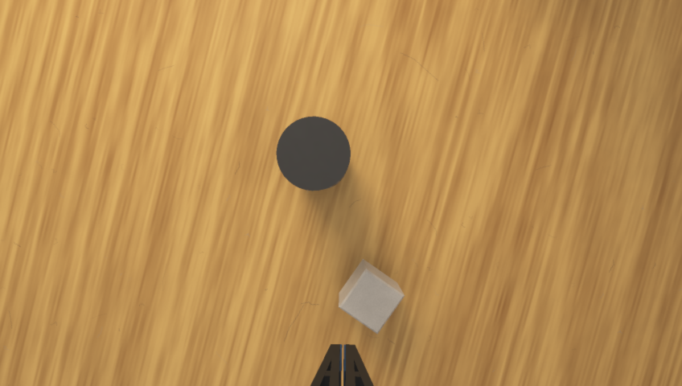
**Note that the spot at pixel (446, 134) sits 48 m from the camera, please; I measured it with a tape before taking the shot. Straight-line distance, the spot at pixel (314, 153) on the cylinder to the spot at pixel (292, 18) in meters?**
~0.12 m

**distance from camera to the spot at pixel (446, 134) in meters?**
That 48 m doesn't fit this picture. I'd estimate 0.24 m.

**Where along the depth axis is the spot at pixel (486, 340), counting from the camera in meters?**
Maybe 0.24 m.

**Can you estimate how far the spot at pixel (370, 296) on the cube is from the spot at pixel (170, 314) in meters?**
Straight line: 0.15 m.

